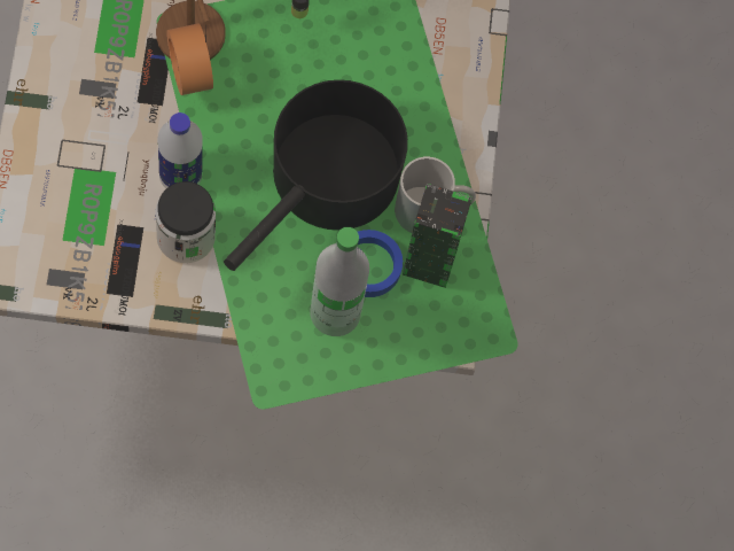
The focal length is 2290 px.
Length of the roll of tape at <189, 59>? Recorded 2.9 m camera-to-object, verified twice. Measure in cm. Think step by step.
Distance from the camera = 290.0 cm (from the question)
Endpoints: (183, 26), (197, 91)
Apparent span = √((197 - 183)² + (91 - 26)²) = 66 px
Actual span = distance from the camera × apparent span / focal length = 290.0 × 66 / 2290 = 8.4 cm
